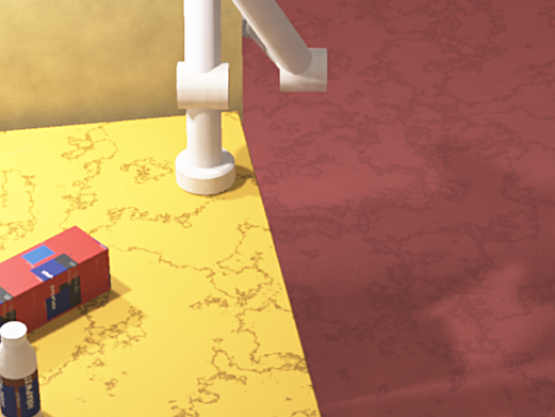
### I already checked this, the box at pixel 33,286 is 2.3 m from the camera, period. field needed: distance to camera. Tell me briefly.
The box at pixel 33,286 sits 2.3 m from the camera.

